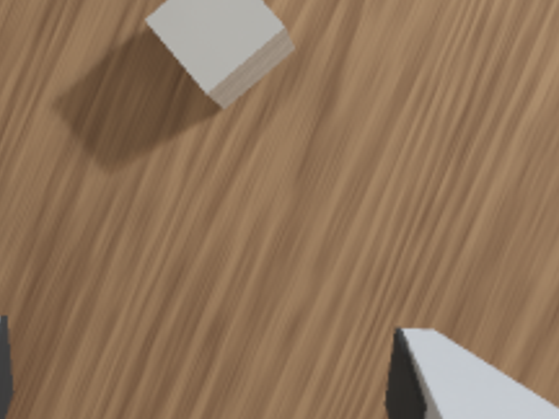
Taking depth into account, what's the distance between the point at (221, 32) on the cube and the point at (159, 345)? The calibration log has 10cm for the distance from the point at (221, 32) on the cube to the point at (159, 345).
No need to estimate: it's 10cm.
